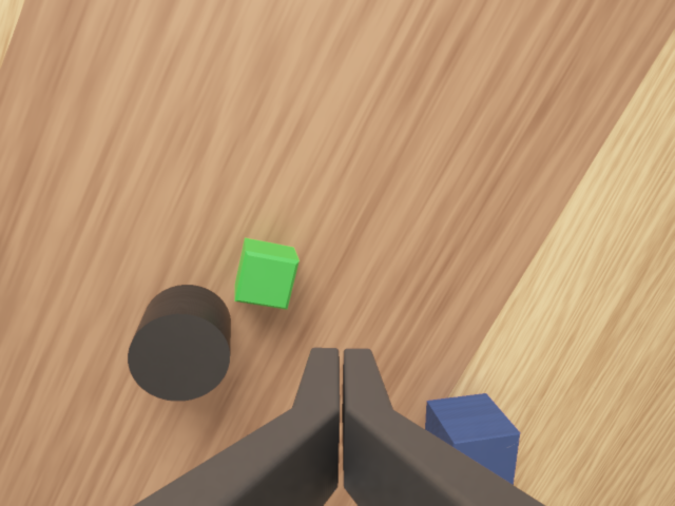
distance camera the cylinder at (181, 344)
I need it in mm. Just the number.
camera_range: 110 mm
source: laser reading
110
